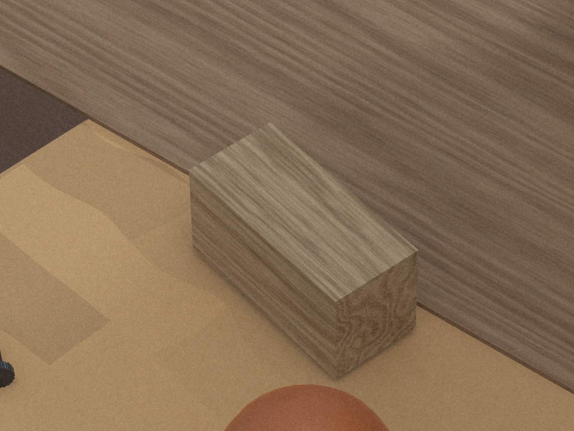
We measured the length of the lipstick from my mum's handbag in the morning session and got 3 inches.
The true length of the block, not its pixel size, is 3.3 inches.
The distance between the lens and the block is 34.6 inches.
